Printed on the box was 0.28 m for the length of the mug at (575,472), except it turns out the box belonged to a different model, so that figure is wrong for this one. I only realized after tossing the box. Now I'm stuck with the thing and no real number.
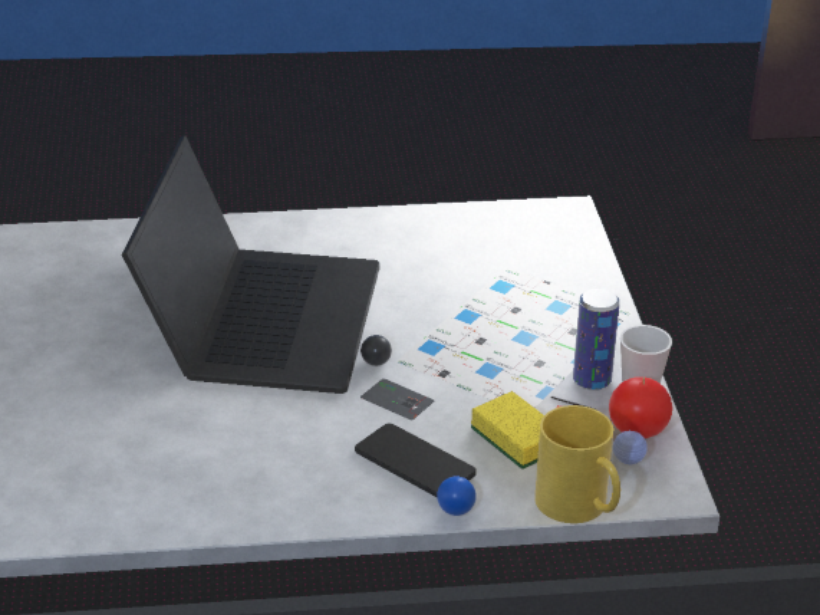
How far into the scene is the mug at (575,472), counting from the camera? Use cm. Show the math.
True span ≈ 14.1 cm
Edge pixels: (577, 405), (577, 522)
Span in pixels = 522 − 405 = 117 px
Focal length ≈ 1680 px
Depth = focal length × true span / span in pixels = 1680 × 14.1 / 117 = 202.5 cm
